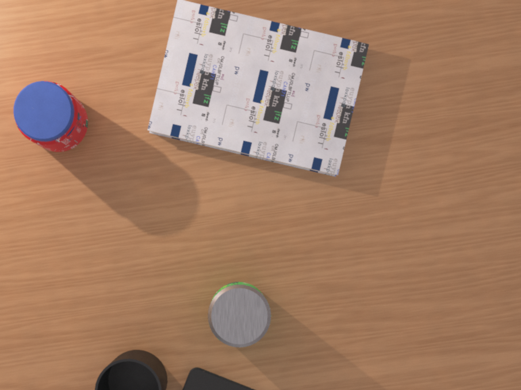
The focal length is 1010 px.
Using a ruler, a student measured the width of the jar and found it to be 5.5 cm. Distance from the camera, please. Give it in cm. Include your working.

Real size = 5.5 cm (your figure)
Endpoints: (28, 138), (72, 95)
Size in pixels = sqrt((72 - 28)^2 + (138 - 95)^2) = 62 px
Distance from the camera = focal length * real size / size in pixels = 1010 * 5.5 / 62 = 89.6 cm
